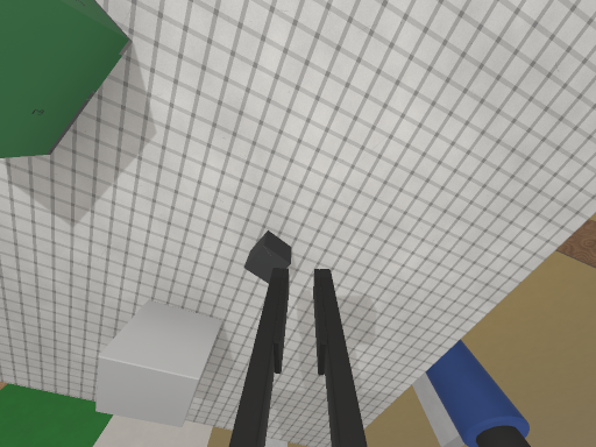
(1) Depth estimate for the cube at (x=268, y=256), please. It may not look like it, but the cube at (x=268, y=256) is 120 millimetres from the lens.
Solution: 120 millimetres
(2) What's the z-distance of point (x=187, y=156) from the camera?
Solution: 117 millimetres
